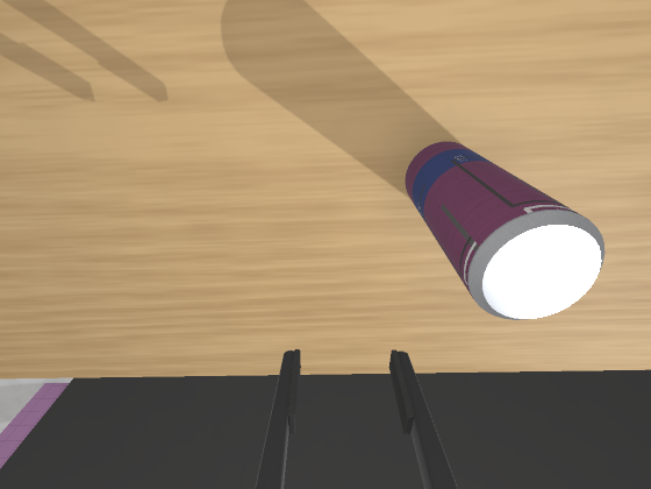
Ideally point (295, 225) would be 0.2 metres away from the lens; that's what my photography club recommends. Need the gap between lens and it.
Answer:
It's about 0.272 metres away.
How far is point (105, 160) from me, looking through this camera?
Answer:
0.246 metres, roughly.
